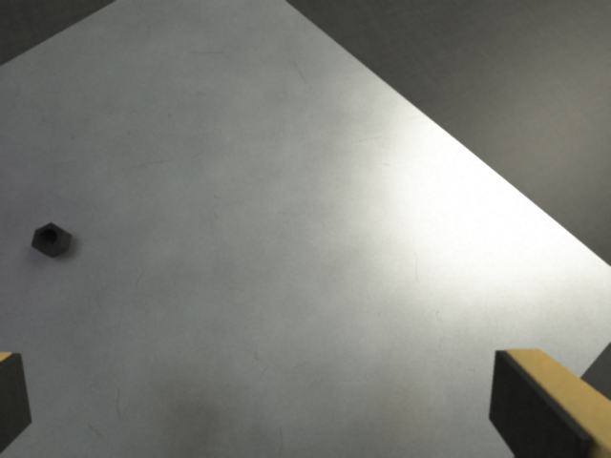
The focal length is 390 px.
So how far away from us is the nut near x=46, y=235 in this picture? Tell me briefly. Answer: Somewhere near 18 cm.
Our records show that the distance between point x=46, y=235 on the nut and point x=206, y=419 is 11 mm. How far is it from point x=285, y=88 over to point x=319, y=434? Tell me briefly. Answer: Looks like 16 cm.
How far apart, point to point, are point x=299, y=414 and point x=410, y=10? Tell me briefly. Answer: Looks like 22 cm.
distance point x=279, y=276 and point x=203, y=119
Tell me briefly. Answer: About 9 cm, straight-line.
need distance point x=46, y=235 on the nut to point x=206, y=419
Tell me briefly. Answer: It looks closer to 11 cm, so I'd double-check that 11 mm.
